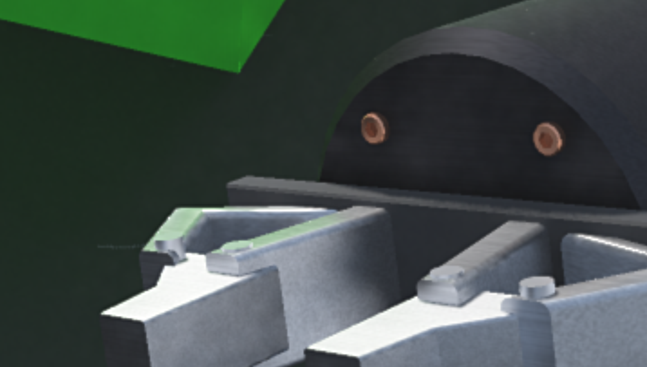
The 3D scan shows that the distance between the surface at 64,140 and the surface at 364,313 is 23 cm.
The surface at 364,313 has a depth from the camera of 25 cm.
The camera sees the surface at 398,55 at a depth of 25 cm.
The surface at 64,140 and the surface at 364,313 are 23 cm apart.
